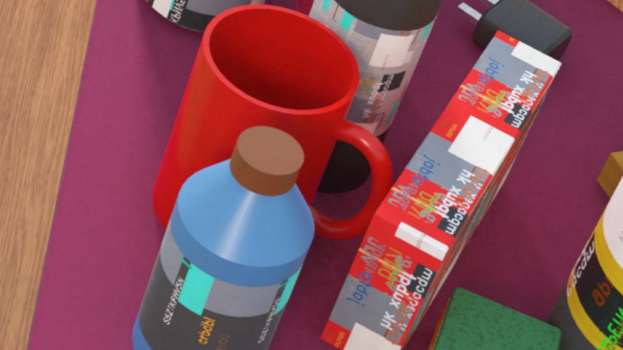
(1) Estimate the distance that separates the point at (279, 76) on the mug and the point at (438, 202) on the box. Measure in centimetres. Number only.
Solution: 12.2
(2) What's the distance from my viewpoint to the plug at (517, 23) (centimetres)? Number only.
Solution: 118.3
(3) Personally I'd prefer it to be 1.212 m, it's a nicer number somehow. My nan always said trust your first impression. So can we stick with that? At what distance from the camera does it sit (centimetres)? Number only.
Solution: 118.3
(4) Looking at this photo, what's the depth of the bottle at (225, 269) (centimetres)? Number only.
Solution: 88.7
